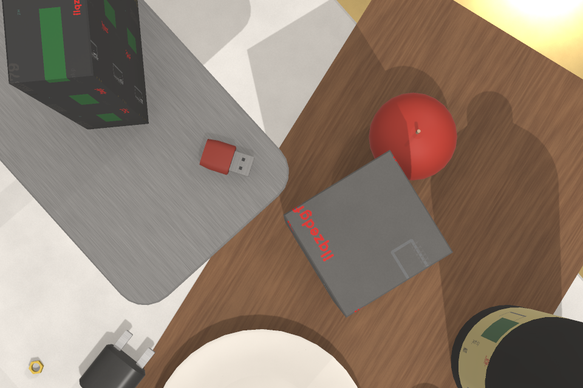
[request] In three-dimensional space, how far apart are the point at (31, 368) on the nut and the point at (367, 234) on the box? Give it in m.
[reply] approx. 0.339 m
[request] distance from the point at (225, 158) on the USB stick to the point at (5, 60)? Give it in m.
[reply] approx. 0.144 m
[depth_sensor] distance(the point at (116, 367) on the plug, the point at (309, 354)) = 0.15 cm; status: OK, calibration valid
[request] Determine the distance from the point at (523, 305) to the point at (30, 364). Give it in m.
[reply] approx. 0.387 m
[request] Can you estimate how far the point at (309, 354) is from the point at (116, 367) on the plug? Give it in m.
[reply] Roughly 0.147 m. The 0.15 cm figure must have the wrong number or unit.
